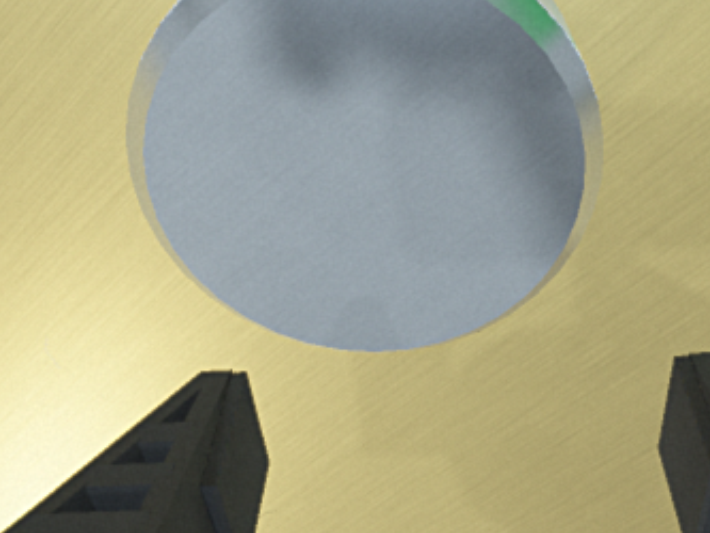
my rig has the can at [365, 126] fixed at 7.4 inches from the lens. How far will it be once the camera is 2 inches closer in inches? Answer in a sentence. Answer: That would be 5.4 inches.
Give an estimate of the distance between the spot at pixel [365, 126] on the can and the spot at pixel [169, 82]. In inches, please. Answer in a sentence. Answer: It comes to 1.7 inches.
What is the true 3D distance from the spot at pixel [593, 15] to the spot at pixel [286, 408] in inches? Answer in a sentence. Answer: I get 7 inches.
